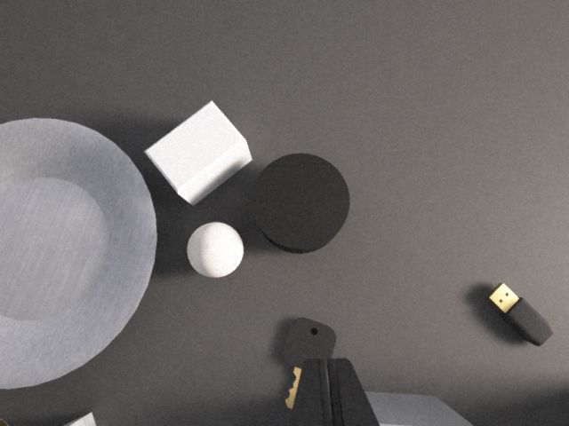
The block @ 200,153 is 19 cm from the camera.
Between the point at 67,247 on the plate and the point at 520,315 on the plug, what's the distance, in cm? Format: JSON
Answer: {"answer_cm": 24.5}
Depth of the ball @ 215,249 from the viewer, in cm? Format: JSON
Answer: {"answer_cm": 18.4}
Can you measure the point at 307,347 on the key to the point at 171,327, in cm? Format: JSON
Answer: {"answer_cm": 7.4}
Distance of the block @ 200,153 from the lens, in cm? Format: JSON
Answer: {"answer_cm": 19}
